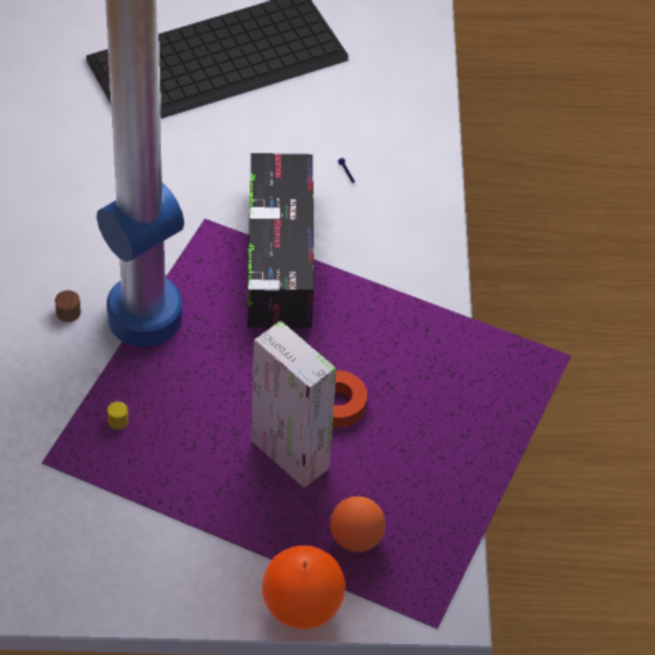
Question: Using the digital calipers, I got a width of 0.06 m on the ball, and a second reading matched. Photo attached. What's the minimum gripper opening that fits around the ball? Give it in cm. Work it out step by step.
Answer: Real size ≈ 6.0 cm, as given
So the width is 6.0 cm.
